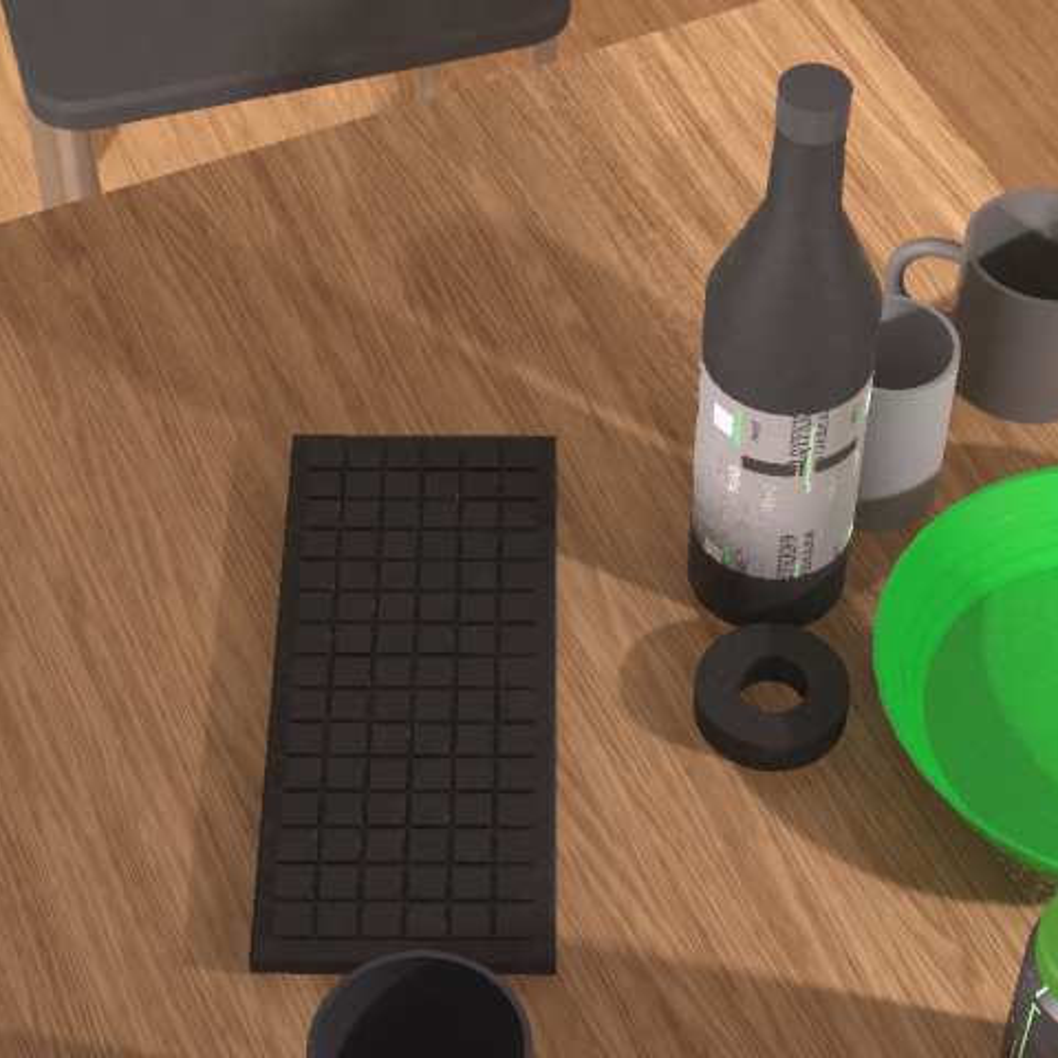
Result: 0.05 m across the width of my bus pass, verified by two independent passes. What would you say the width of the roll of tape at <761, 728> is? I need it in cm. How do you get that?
Depth ≈ 126.1 cm
Opposite edges: (695, 697), (849, 697)
Span in the image = 849 − 695 = 154 px
Focal length ≈ 2790 px
Actual span = depth × span in the image / focal length = 126.1 × 154 / 2790 = 7.0 cm
